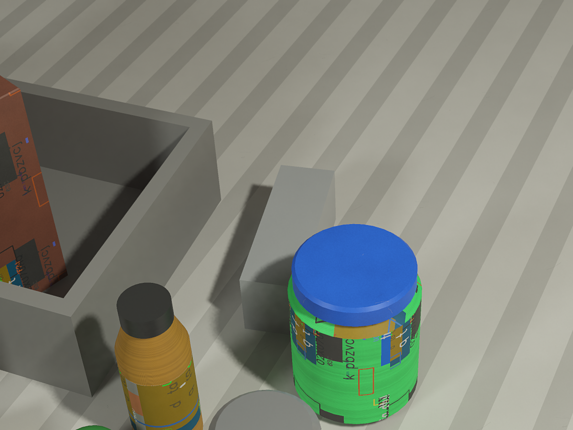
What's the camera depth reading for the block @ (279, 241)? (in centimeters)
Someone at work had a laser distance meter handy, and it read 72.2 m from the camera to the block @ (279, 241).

72.2 m can't be right. It looks like about 72.2 cm.

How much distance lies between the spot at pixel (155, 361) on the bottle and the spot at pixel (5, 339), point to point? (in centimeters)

Approx. 13.4 cm

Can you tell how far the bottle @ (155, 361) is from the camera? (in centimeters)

Approx. 60 cm

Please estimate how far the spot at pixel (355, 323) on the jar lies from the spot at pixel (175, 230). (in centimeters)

Approx. 19.9 cm

